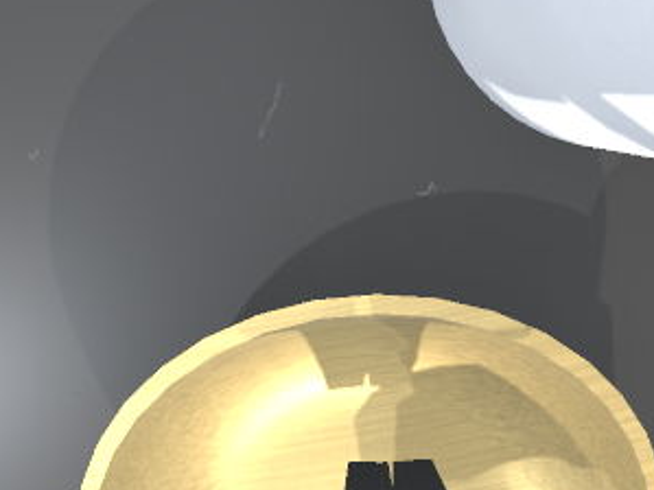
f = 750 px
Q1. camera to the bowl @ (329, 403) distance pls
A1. The distance between the lens and the bowl @ (329, 403) is 14.1 centimetres.

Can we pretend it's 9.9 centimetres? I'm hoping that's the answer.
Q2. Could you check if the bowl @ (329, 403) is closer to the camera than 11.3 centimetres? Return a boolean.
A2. false

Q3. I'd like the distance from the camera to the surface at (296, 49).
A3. Along the camera's viewing axis, the surface at (296, 49) is 13.3 centimetres out.

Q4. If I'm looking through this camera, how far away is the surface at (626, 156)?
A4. Along the camera's viewing axis, the surface at (626, 156) is 13.6 centimetres out.

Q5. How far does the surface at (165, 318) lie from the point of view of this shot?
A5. Seen from the camera, the surface at (165, 318) lies at a depth of 14.3 centimetres.

